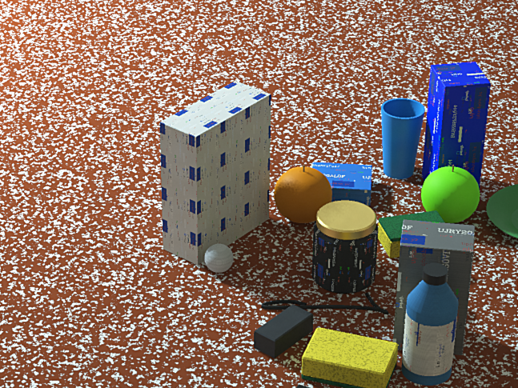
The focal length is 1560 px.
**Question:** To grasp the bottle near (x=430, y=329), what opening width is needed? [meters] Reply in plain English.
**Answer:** Somewhere near 0.06 m.

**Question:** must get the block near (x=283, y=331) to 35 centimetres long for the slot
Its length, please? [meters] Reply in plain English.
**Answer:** I'd say 0.08 m.

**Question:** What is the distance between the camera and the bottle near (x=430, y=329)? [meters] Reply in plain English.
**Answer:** It's roughly 1.89 m from the lens.

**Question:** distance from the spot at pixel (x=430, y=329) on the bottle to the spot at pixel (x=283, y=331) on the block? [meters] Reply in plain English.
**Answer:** roughly 0.2 m

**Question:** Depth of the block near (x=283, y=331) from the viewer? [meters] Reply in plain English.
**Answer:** Roughly 1.98 m from the viewpoint.

